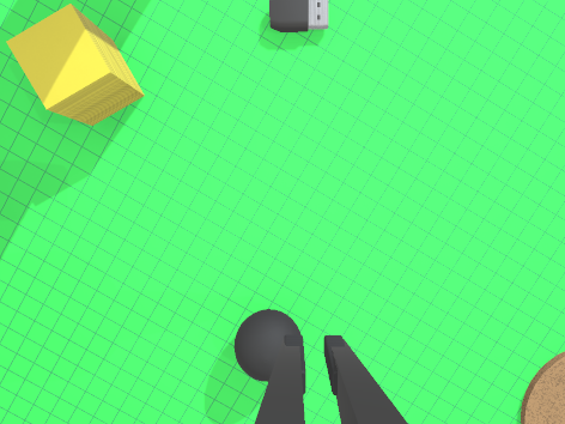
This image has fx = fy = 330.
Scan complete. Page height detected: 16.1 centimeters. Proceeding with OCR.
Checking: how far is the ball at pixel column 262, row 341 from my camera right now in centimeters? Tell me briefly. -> Roughly 17.4 centimeters from the viewpoint.
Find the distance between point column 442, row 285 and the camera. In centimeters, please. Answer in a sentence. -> It's roughly 20.6 centimeters from the lens.
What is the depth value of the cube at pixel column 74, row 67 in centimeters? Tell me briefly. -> Close to 17.1 centimeters.
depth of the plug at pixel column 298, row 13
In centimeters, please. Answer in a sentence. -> It's roughly 19.4 centimeters from the lens.
